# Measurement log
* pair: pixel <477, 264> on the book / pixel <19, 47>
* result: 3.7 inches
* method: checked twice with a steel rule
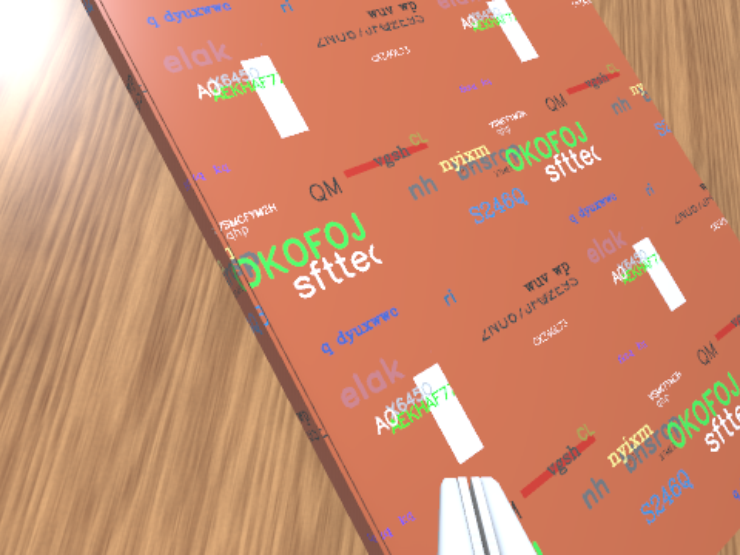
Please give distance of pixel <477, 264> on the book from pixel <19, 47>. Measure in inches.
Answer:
3.7 inches
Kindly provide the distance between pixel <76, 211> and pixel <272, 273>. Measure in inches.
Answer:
~1.4 inches
